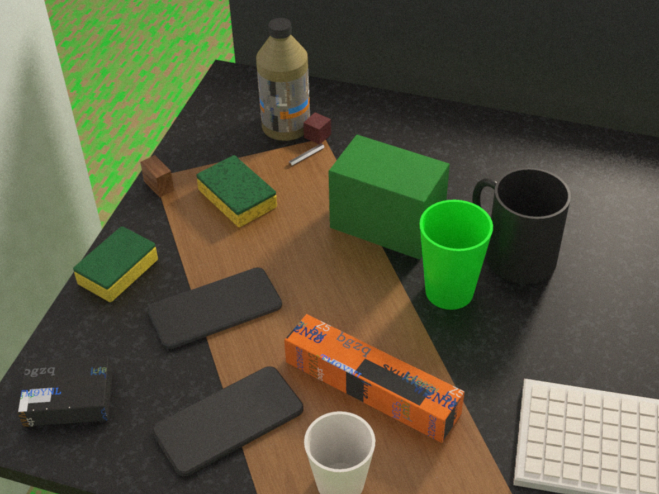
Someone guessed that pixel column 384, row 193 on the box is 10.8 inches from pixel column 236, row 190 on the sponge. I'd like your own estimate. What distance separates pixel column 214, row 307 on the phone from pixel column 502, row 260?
13.8 inches

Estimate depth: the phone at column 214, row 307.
47.2 inches

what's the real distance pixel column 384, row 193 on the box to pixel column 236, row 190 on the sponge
8.4 inches

